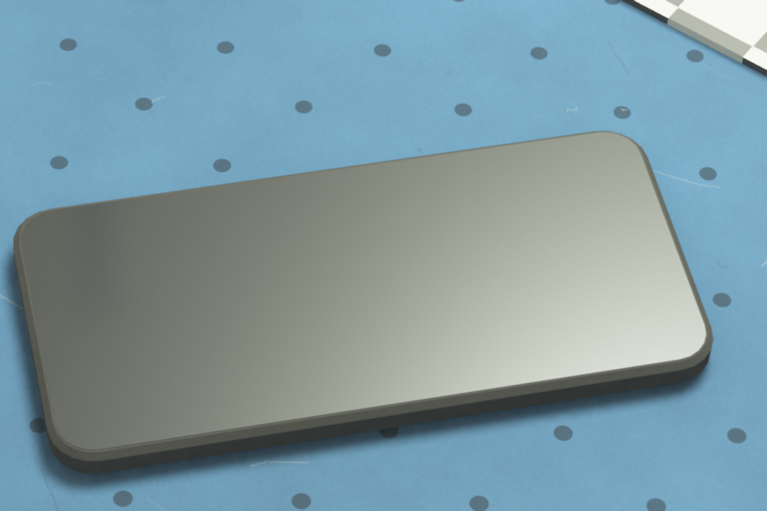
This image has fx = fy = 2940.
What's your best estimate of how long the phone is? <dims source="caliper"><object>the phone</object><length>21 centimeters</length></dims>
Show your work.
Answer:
Actual span ≈ 21.0 cm (your figure)
There's nothing to calculate: the length is 21.0 cm.
